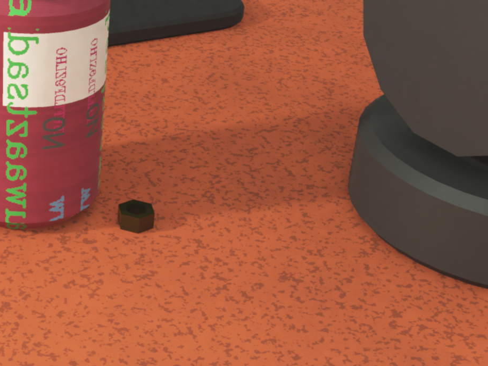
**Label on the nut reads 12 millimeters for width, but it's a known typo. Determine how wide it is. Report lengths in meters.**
0.014

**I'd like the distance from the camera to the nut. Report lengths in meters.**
0.429

